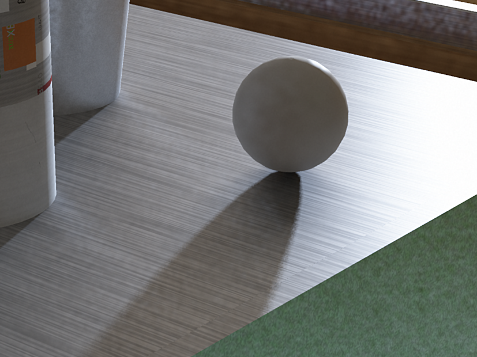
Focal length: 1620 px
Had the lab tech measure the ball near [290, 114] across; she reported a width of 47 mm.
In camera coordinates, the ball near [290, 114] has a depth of 648 mm.
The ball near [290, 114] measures 47 mm across.
